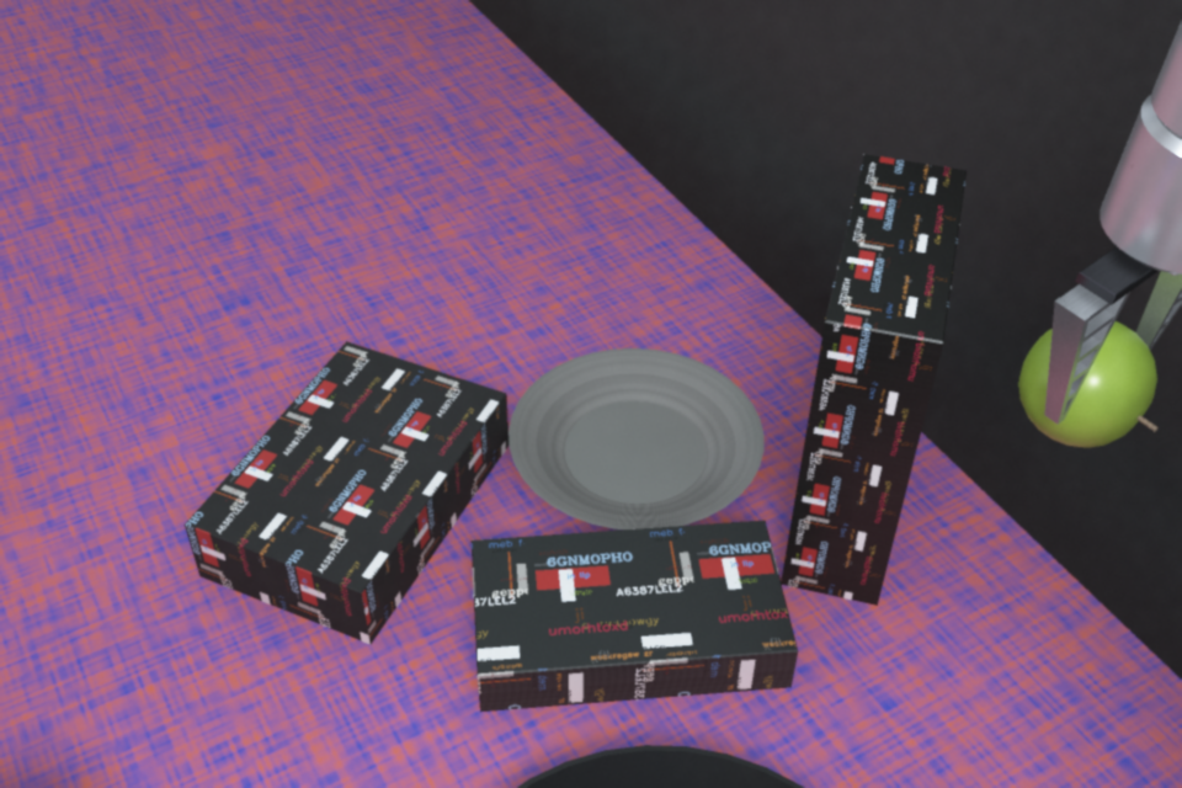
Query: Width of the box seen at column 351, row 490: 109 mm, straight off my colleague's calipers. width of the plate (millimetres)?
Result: 140 mm
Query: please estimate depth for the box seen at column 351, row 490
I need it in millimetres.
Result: 687 mm
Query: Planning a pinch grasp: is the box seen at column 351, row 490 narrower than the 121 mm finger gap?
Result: yes
